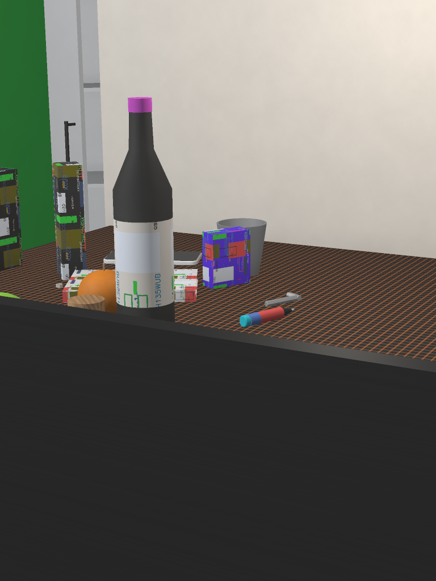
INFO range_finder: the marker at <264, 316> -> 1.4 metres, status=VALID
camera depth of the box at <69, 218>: 1.64 metres
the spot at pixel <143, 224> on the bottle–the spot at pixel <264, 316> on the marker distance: 0.22 metres
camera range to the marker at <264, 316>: 1.4 metres
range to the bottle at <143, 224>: 1.31 metres
